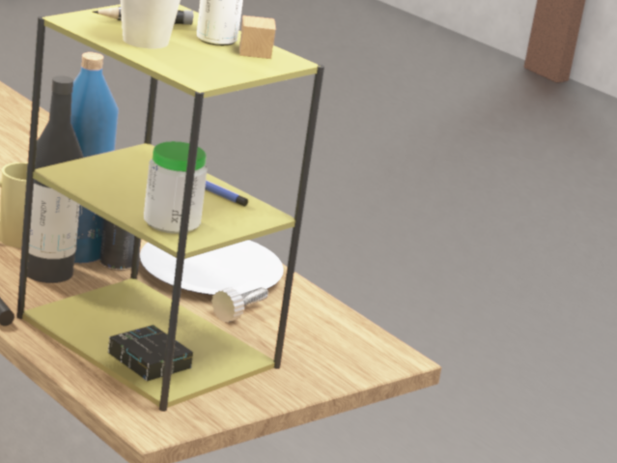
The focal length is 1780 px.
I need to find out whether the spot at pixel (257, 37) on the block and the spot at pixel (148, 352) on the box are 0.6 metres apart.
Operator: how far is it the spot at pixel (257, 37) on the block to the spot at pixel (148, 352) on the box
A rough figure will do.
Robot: approx 0.4 metres
